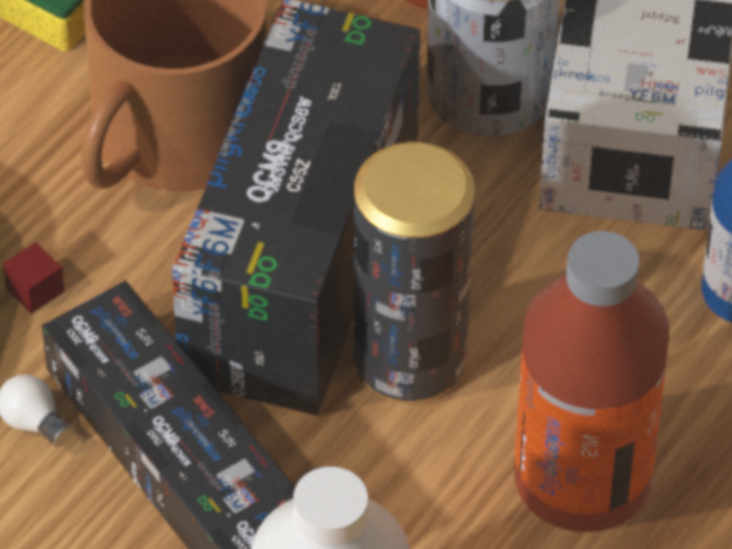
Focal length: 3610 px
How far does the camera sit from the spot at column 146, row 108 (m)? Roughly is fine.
1.7
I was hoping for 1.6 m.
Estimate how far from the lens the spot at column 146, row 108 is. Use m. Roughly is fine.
1.7
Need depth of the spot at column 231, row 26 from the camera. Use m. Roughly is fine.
1.8
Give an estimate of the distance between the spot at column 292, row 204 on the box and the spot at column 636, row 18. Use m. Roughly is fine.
0.2
